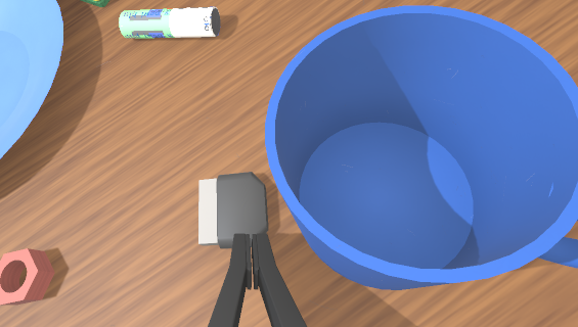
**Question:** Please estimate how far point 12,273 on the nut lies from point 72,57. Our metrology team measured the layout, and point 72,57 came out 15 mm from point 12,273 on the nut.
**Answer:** 15 mm can't be right. It looks like about 15 cm.

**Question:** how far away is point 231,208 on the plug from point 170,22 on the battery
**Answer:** 12 cm

